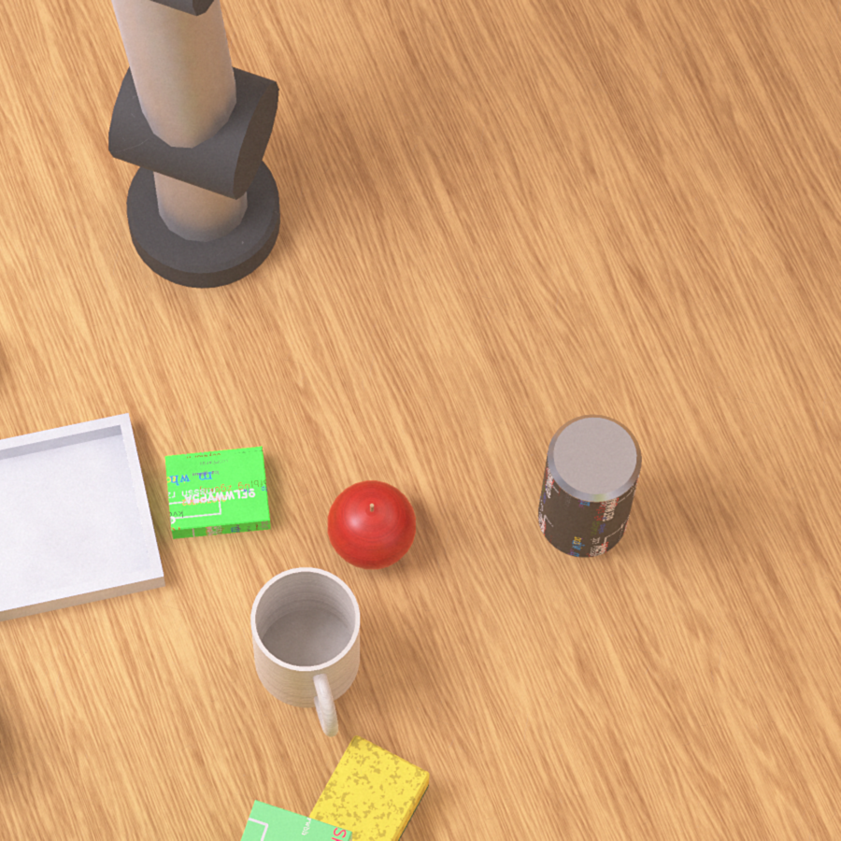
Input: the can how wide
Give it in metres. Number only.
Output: 0.06
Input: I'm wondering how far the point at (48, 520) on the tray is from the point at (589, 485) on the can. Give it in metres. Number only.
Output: 0.41
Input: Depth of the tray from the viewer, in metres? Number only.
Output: 2.16
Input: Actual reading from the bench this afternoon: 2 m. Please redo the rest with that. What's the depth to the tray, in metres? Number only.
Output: 2
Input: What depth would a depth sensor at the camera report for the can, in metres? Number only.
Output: 1.88
